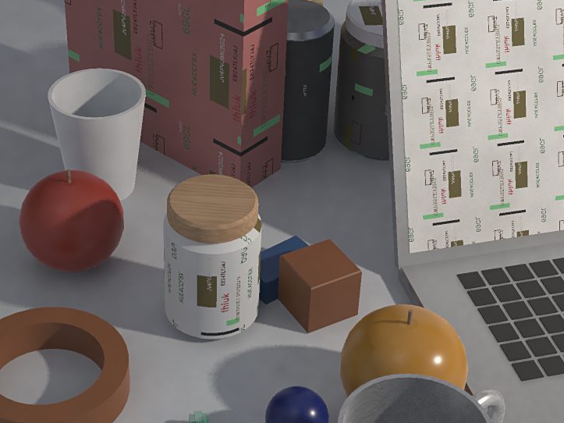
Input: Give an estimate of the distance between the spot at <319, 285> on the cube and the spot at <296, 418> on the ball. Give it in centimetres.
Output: 12 centimeters
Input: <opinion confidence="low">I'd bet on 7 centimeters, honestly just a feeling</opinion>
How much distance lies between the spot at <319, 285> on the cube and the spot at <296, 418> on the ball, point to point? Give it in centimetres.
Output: 12 centimeters
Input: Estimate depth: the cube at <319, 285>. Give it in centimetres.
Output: 86 centimeters
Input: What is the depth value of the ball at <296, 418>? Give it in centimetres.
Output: 77 centimeters
